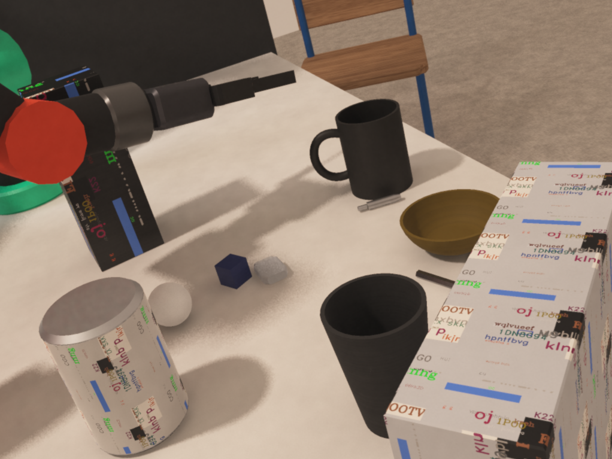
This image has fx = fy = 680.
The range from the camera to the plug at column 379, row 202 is 71.8 centimeters.
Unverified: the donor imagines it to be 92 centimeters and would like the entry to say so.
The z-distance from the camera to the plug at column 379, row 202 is 71.8 centimeters.
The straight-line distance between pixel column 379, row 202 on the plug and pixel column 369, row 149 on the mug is 5.7 centimeters.
